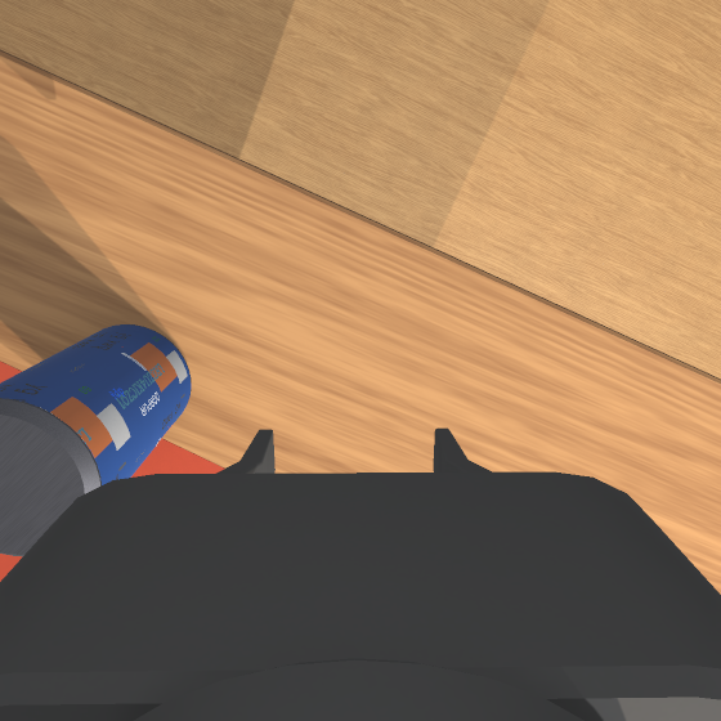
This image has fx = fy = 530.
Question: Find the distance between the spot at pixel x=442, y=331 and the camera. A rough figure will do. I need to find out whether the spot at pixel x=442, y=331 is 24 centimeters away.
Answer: 30 centimeters

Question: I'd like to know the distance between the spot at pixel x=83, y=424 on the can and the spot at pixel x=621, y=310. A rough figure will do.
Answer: 125 centimeters

